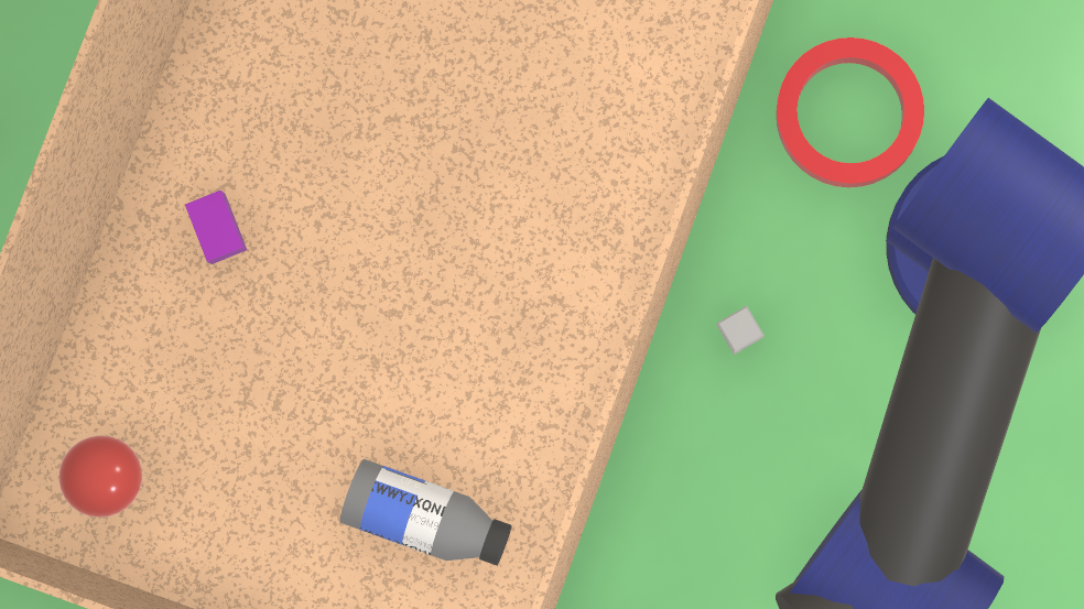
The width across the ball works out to 0.06 meters.
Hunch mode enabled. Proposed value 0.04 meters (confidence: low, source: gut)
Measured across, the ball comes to 0.06 meters.
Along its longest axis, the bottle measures 0.11 meters.
